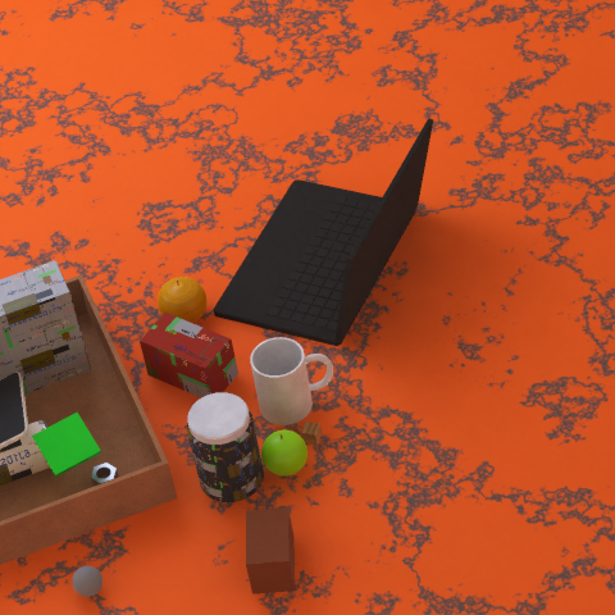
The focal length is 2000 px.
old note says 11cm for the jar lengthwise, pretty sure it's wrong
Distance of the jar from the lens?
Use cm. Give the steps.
Real size ~ 15.0 cm
Endpoints: (212, 393), (237, 499)
Size in the image = sqrt((237 - 212)**2 + (499 - 393)**2) = 109 px
Distance from the camera = focal length * real size / size in the image = 2000 * 15.0 / 109 = 275.2 cm
